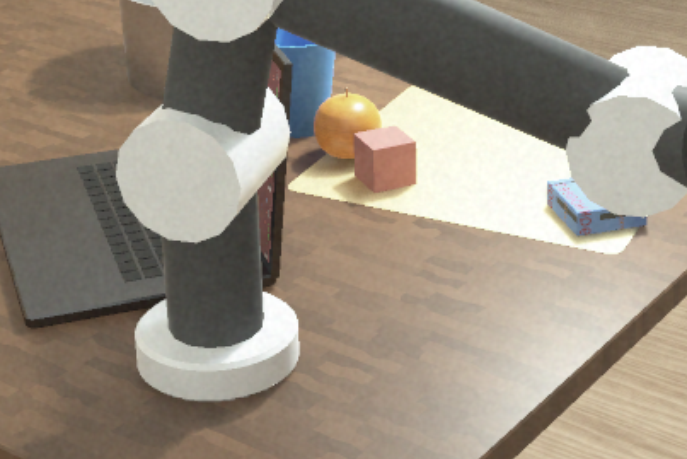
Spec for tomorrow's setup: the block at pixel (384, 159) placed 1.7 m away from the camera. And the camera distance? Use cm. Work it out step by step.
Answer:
Actual size ≈ 6.1 cm
Endpoints: (354, 160), (414, 157)
Apparent size = √((414 − 354)² + (160 − 157)²) = 60 px
Focal length ≈ 1590 px
Distance from the camera = focal length × actual size ÷ apparent size = 1590 × 6.1 ÷ 60 = 161.7 cm
